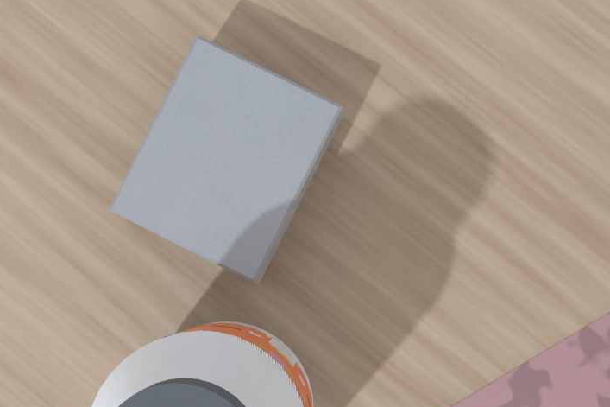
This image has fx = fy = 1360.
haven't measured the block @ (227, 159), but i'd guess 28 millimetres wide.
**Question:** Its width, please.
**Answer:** Roughly 41 millimetres

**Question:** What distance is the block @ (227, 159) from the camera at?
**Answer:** Roughly 331 millimetres

